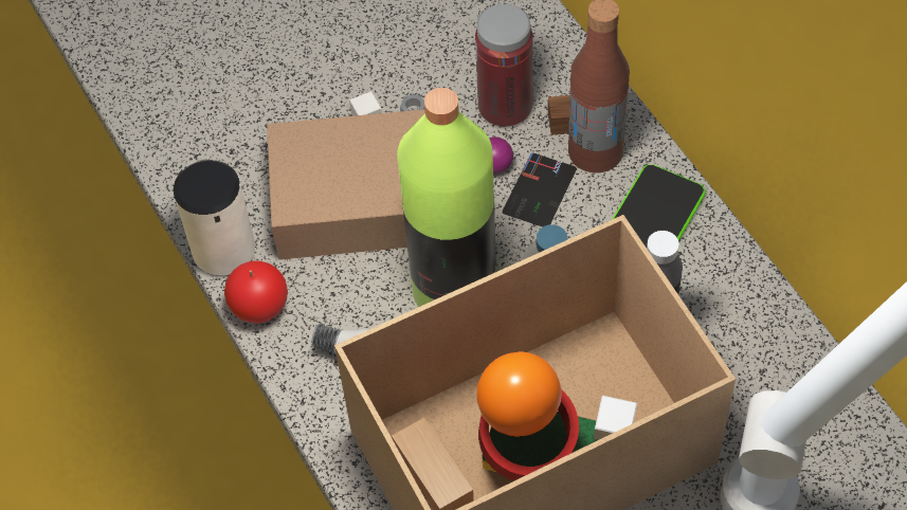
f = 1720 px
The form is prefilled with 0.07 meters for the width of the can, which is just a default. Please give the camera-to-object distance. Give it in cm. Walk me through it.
Physical span ≈ 6.5 cm
Opposite edges: (183, 227), (246, 208)
Span in the image = √((246 − 183)² + (227 − 208)²) = 66 px
Depth = focal length × physical span / span in the image = 1720 × 6.5 / 66 = 169.4 cm
